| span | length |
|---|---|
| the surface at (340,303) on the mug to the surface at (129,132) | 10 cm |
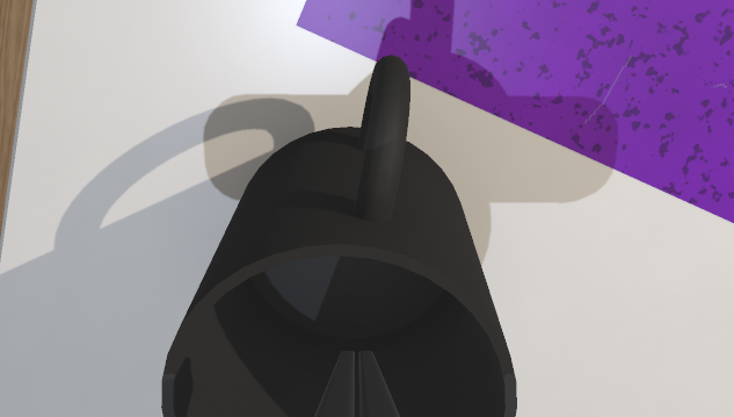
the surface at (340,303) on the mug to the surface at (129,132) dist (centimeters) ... 10
